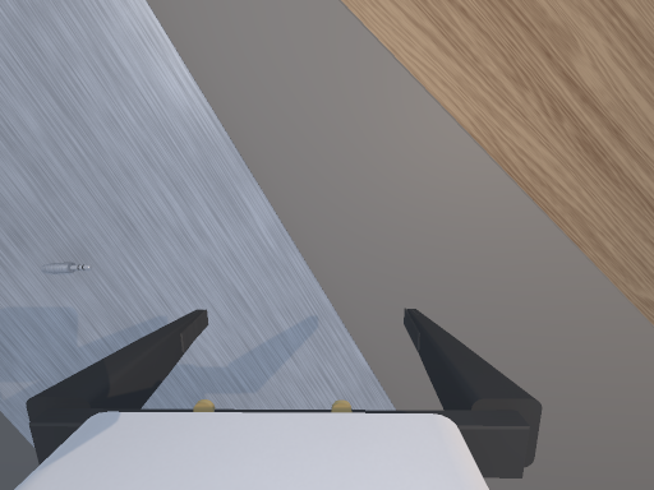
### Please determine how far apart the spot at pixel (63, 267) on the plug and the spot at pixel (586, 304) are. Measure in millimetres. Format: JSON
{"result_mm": 393}

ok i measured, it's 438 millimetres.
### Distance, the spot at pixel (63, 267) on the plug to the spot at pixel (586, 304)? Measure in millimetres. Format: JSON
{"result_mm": 438}

